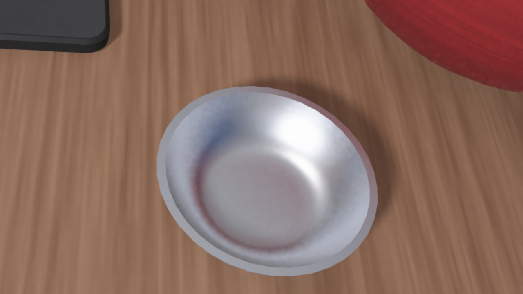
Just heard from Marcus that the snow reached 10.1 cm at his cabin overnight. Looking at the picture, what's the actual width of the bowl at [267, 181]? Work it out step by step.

Distance ≈ 25.6 cm
Edge pixels: (165, 130), (368, 232)
Size in pixels = sqrt((368 - 165)^2 + (232 - 130)^2) = 227 px
Focal length ≈ 740 px
Physical size = distance * size in pixels / focal length = 25.6 * 227 / 740 = 7.9 cm
